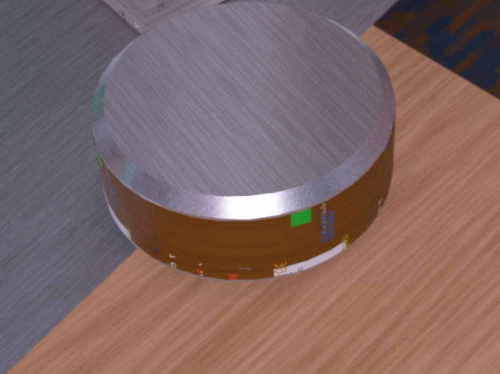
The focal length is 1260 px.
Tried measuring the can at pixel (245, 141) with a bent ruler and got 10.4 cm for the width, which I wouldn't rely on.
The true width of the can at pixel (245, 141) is 8.1 cm.
